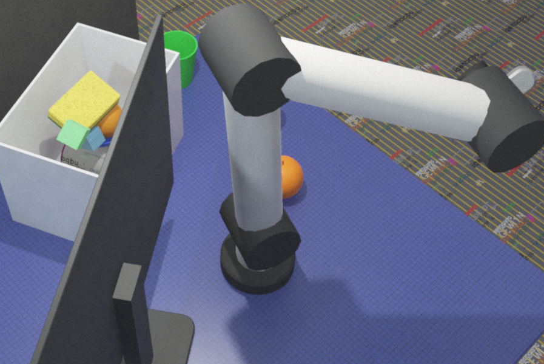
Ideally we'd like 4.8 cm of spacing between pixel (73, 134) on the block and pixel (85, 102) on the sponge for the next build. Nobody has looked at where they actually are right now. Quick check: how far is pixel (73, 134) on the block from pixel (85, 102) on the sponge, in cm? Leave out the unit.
8.3

